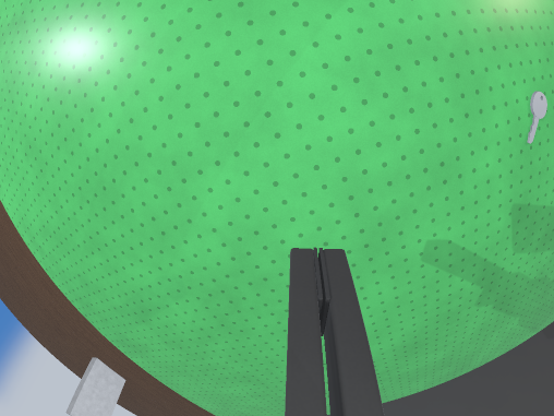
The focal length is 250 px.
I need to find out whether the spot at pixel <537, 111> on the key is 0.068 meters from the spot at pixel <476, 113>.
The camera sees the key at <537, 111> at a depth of 0.109 meters.
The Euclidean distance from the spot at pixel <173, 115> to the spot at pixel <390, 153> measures 0.137 meters.
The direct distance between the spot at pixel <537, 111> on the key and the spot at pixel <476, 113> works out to 0.069 meters.
